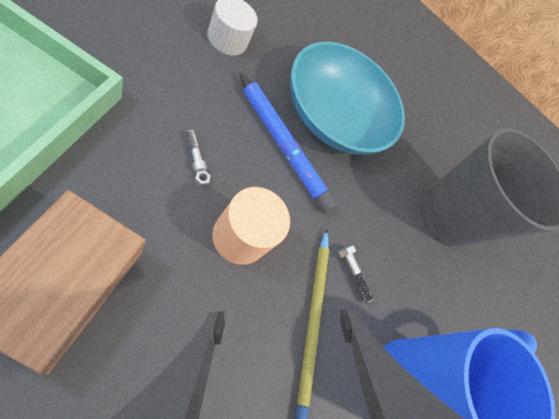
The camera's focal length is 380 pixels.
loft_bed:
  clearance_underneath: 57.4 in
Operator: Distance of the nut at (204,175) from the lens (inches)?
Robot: 10.9
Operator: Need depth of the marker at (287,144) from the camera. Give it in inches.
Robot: 12.1
